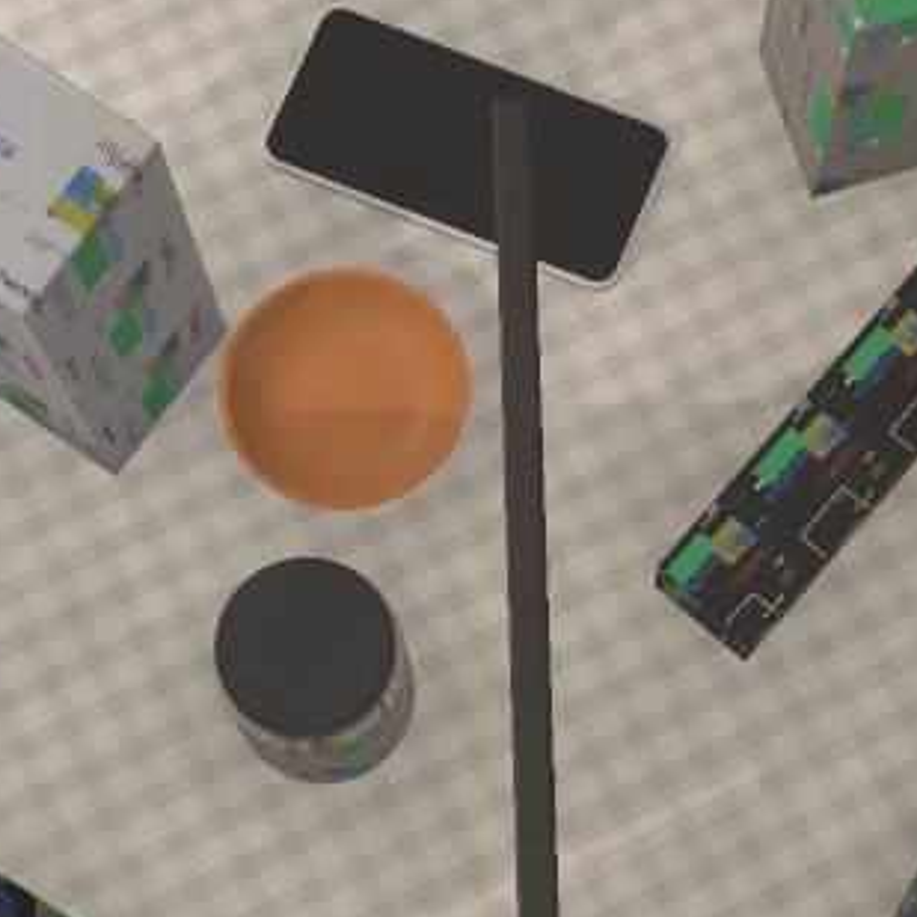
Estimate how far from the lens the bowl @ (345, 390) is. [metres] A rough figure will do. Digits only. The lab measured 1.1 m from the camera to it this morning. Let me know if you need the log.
1.1
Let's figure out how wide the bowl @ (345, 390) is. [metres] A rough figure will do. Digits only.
0.09
